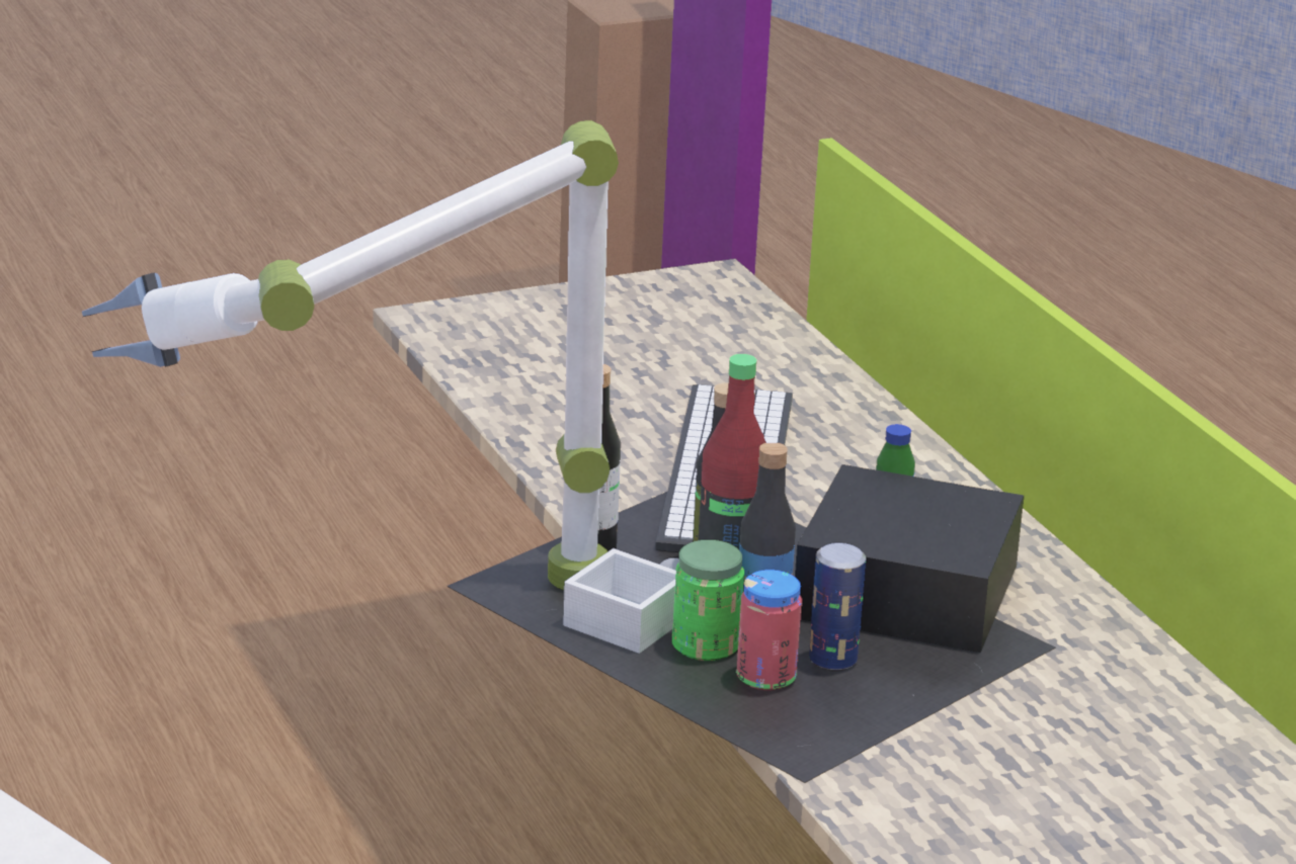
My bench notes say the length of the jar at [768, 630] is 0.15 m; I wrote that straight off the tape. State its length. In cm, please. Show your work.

True span ≈ 15.0 cm (as stated)
So the length is 15.0 cm.
